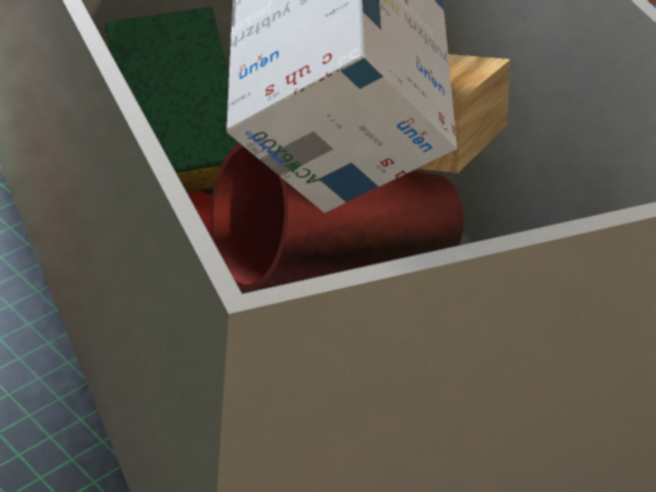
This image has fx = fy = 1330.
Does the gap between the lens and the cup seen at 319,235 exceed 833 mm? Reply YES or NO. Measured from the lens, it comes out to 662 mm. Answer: NO
